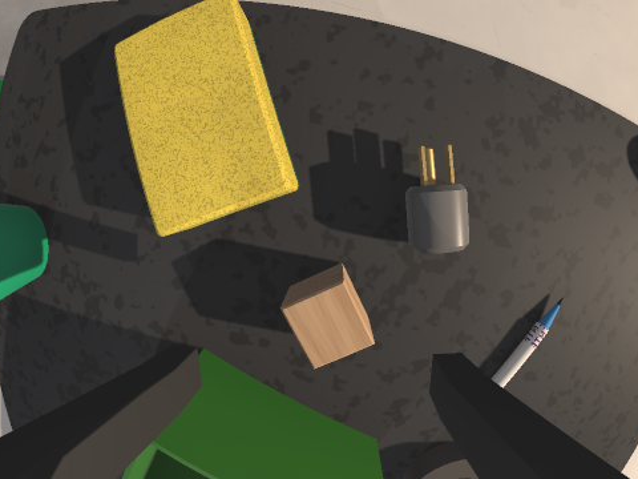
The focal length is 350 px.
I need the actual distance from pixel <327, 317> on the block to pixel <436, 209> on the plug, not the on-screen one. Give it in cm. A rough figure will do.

6 cm

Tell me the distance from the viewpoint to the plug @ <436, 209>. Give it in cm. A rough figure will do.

14 cm

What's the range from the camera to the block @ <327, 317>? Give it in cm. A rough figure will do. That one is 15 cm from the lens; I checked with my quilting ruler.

15 cm

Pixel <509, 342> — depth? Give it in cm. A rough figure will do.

19 cm

